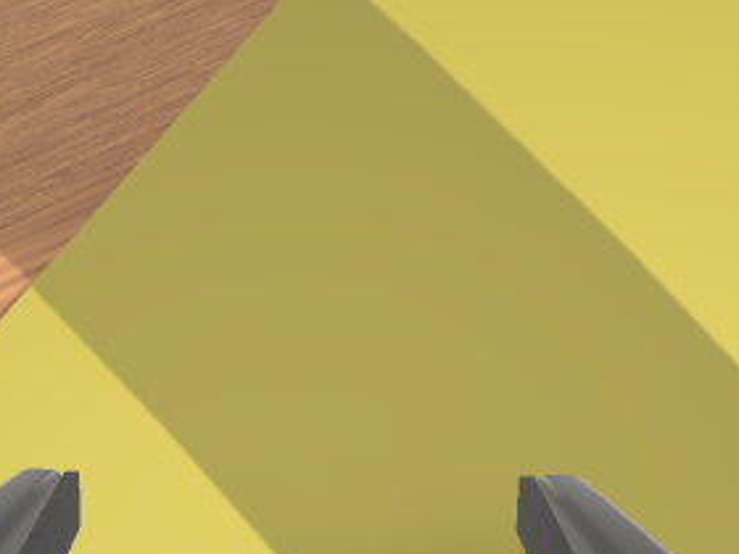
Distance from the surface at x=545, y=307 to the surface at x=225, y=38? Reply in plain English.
Measured point to point, the surface at x=225, y=38 and the surface at x=545, y=307 are 70.5 centimeters apart.
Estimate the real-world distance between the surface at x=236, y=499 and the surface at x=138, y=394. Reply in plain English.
A straight line from the surface at x=236, y=499 to the surface at x=138, y=394 would be 4.2 centimeters long.
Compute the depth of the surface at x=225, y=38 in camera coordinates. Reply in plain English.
Measured from the camera, the surface at x=225, y=38 is 91.6 centimeters away.
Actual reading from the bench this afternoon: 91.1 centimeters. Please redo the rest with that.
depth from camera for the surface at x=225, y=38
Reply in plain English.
Measured from the camera, the surface at x=225, y=38 is 91.1 centimeters away.
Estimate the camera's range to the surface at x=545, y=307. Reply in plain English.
The camera sees the surface at x=545, y=307 at a depth of 28.8 centimeters.
